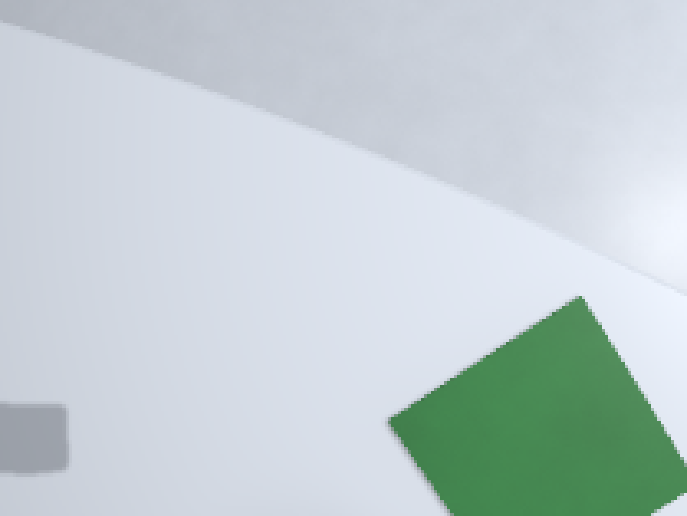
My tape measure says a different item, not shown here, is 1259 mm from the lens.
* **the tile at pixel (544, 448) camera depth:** 295 mm
